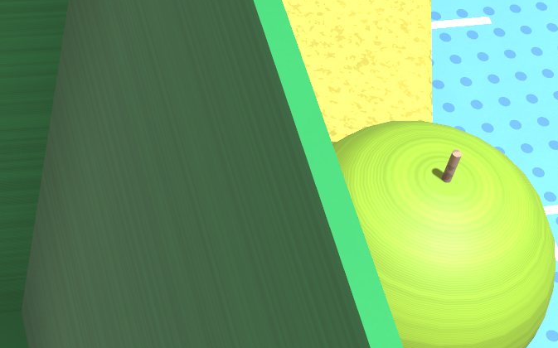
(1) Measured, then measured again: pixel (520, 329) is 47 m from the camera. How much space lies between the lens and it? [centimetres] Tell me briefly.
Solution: About 47 cm, going by the photo. Is 47 m a typo?
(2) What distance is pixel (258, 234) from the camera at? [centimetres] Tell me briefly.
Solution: Roughly 28.3 cm from the viewpoint.
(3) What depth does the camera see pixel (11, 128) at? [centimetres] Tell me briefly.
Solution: It's 43.4 cm away.
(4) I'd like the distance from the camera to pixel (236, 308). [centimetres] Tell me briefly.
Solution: Pixel (236, 308) sits about 29.8 cm away.
